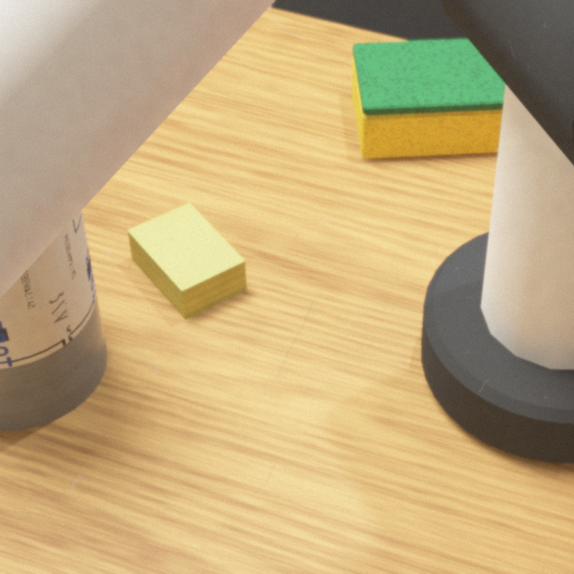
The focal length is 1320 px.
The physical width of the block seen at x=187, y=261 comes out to 3.8cm.
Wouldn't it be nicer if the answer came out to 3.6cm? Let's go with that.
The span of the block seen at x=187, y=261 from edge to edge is 3.8cm.
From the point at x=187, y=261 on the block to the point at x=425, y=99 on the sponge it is 15.5cm.
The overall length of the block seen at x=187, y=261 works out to 5.4cm.
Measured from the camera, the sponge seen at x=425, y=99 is 68.6cm away.
